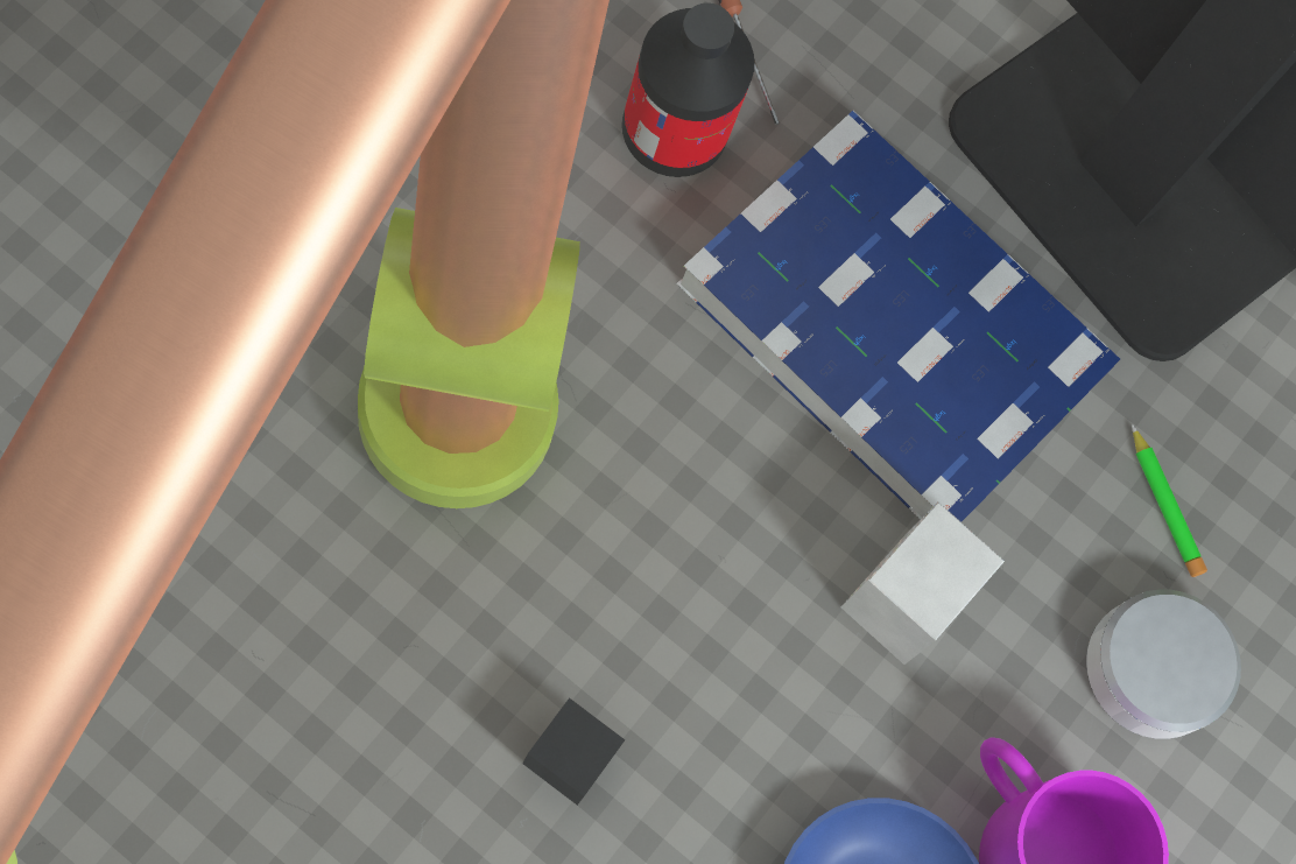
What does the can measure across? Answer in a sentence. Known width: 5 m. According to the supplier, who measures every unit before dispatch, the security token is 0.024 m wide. I think there's been a mix-up: it looks like 0.09 m, not 5 m.
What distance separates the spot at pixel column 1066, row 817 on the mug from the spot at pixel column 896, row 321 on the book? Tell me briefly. ~0.31 m
